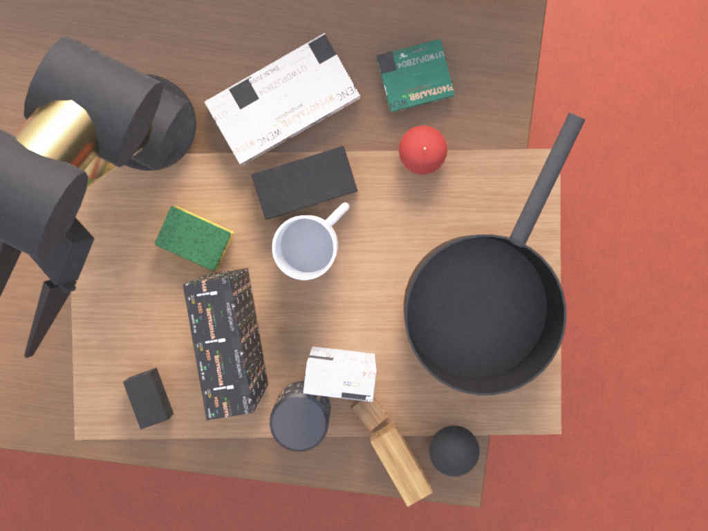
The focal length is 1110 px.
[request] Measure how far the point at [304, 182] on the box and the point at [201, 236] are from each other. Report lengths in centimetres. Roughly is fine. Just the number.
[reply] 15
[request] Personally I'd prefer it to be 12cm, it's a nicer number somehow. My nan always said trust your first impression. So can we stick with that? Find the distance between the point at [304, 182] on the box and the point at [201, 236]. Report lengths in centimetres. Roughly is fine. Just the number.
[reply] 15
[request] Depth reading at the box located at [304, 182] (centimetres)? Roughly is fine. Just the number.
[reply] 143
